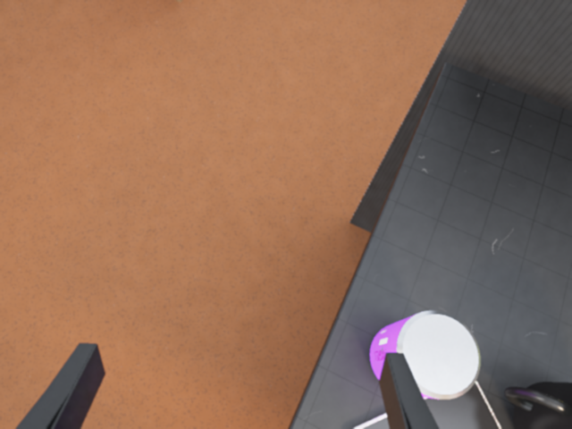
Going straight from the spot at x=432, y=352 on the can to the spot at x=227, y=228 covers 45.3 in.
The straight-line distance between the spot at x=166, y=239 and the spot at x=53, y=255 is 15.1 in.
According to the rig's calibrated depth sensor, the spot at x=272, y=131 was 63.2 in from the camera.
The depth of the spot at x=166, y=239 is 56.1 in.
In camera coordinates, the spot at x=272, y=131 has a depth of 63.2 in.
